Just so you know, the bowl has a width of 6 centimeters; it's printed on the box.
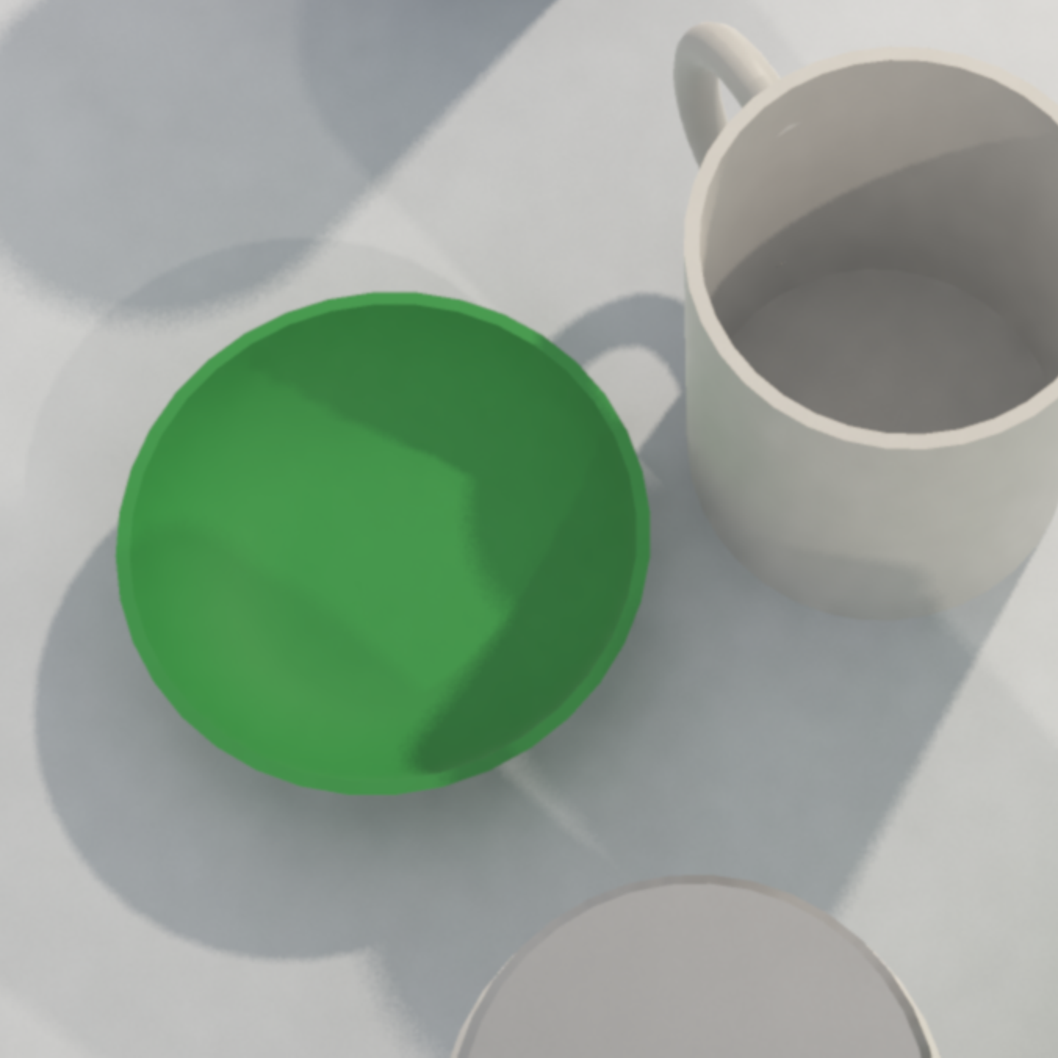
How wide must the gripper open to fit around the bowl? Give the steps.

Actual size ≈ 6.0 cm (from the question)
There's nothing to calculate: the width is 6.0 cm.
